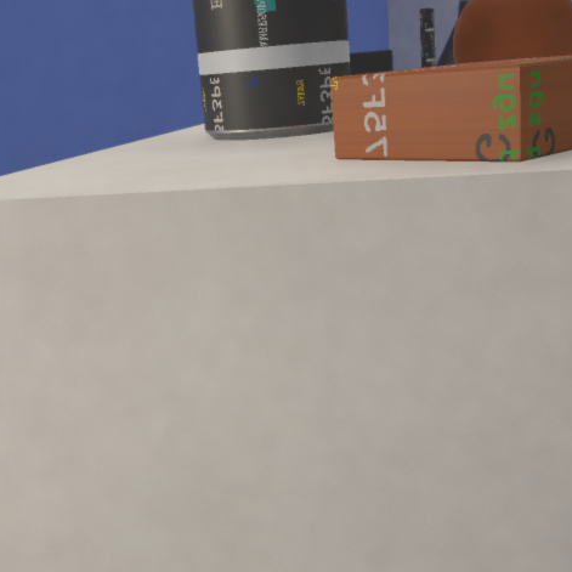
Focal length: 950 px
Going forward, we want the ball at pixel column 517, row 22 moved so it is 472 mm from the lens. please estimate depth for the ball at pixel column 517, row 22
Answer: The ball at pixel column 517, row 22 sits about 491 mm away.
